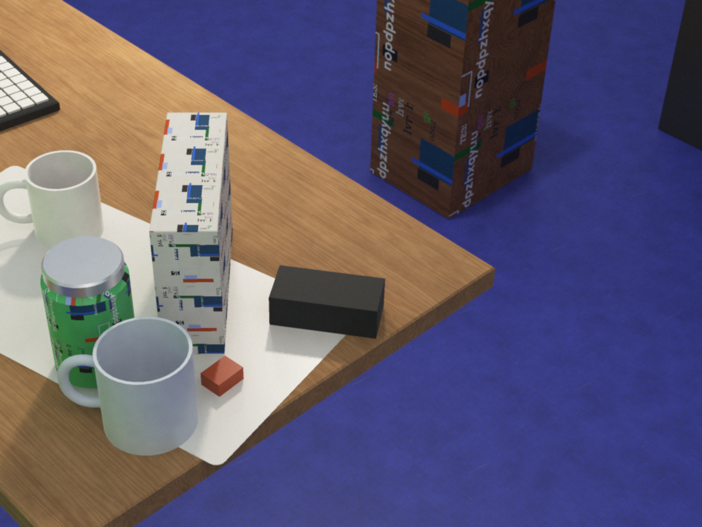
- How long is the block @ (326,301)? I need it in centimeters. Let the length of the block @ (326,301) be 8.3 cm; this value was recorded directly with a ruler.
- 8.3 cm
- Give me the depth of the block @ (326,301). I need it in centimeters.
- Approximately 88.5 cm
